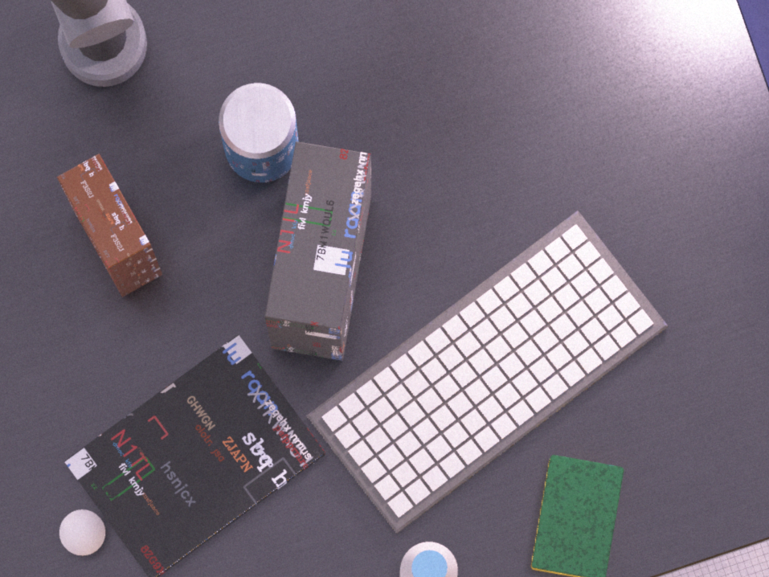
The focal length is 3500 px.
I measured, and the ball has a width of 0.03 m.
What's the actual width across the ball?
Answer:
The stated value is 0.03 m.
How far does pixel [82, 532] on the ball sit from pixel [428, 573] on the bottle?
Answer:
0.24 m
